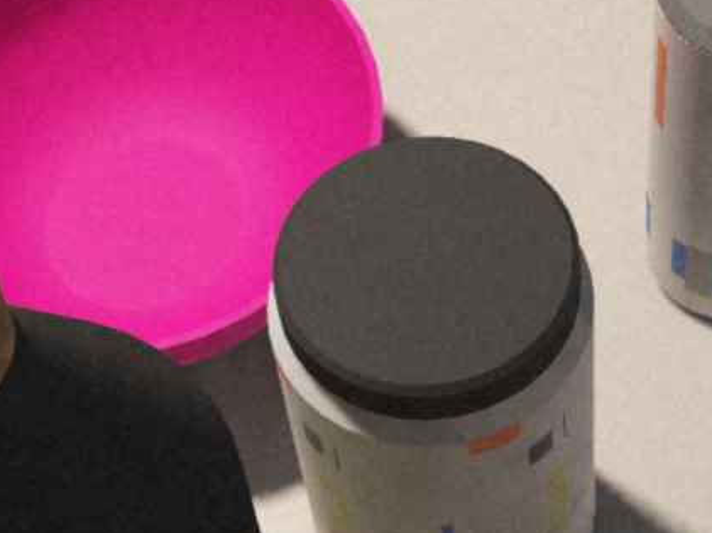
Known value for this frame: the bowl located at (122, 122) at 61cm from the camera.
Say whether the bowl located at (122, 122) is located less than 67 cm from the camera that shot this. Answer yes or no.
yes

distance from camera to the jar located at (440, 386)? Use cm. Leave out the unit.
42.7

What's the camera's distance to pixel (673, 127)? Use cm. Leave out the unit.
51

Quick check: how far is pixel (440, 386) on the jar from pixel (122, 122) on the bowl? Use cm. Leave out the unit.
20.8

